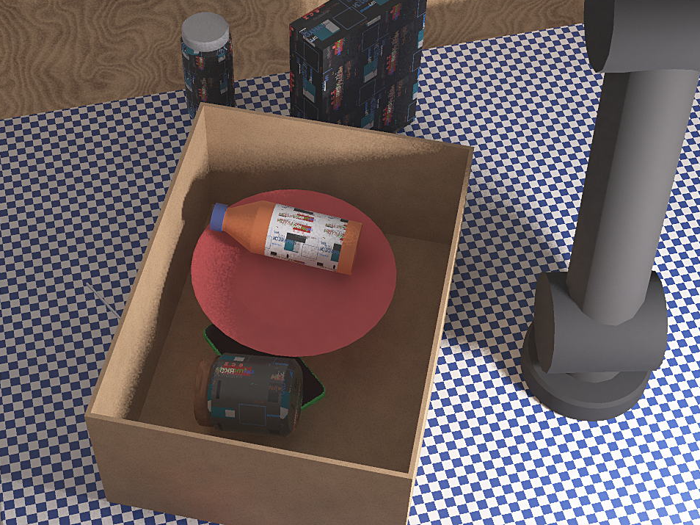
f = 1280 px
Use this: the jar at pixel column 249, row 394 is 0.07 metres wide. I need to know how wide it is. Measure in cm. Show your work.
True size ≈ 7.0 cm (as stated)
Answer: 7.0 cm
